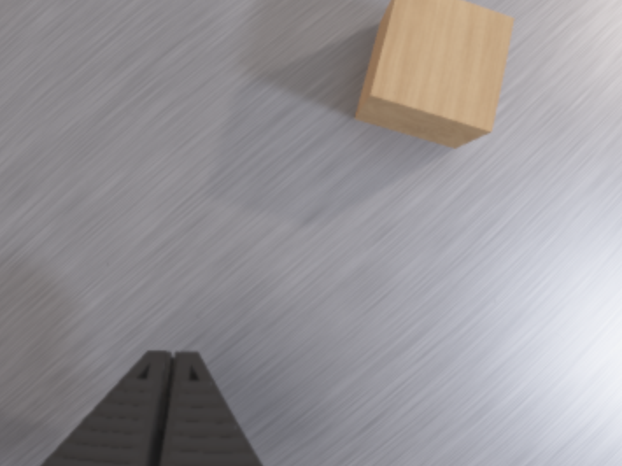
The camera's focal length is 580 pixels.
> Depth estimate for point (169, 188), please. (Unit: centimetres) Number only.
16.7
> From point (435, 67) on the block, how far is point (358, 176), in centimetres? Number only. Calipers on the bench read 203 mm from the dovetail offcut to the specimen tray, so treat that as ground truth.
4.3
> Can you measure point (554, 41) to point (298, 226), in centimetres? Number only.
10.3
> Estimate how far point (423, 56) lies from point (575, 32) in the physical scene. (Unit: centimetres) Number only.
7.4
